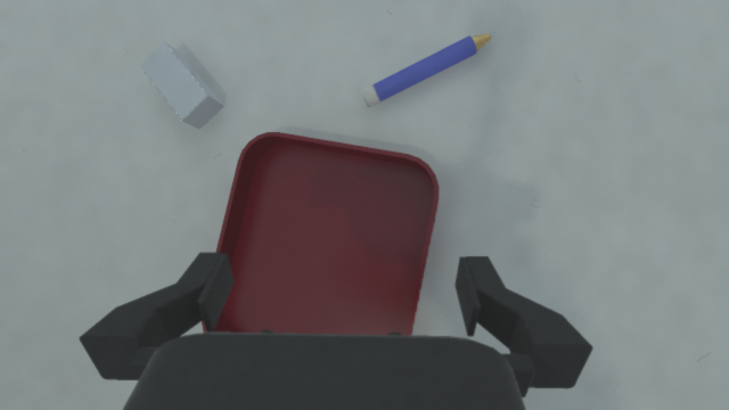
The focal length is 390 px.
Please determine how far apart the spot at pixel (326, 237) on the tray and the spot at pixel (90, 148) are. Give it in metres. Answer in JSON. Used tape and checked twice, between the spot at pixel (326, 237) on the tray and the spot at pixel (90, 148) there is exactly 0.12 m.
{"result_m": 0.12}

